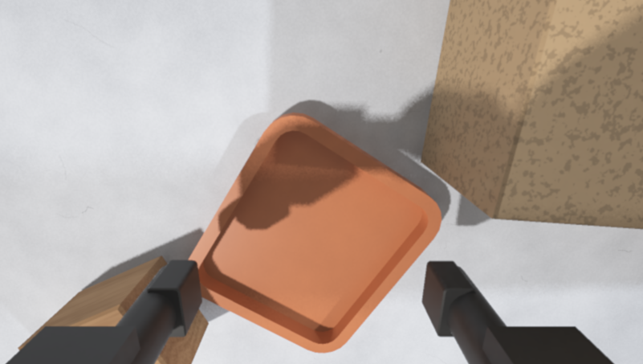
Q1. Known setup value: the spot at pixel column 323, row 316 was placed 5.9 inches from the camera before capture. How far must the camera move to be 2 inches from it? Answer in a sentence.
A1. It works out to 3.9 inches.

